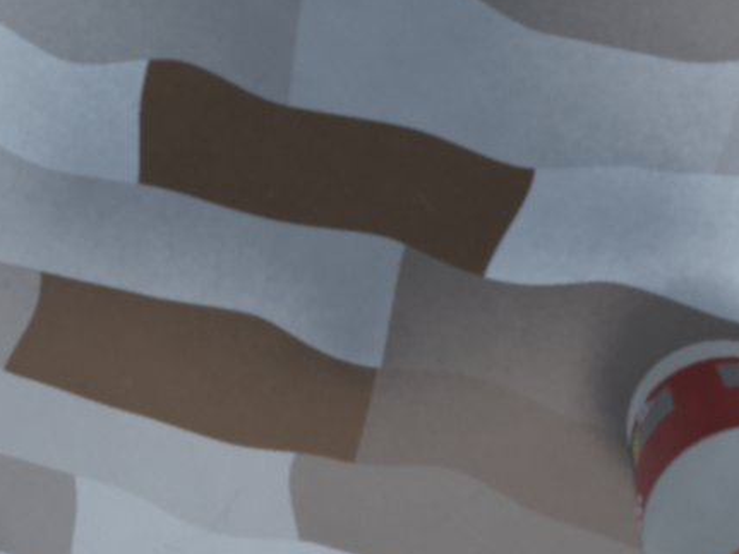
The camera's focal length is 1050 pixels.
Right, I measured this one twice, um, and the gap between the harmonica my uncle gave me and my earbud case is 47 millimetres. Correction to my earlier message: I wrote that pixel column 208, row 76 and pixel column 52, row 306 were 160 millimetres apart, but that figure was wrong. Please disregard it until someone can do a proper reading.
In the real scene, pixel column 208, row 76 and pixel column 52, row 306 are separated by 77 millimetres, point to point.
